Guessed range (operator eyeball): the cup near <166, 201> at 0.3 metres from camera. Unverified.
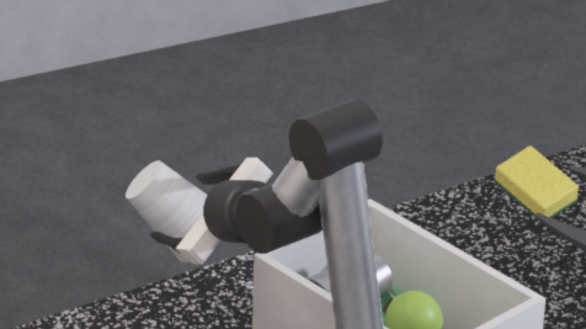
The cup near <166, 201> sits 3.1 metres from the camera.
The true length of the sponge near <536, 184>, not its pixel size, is 0.1 metres.
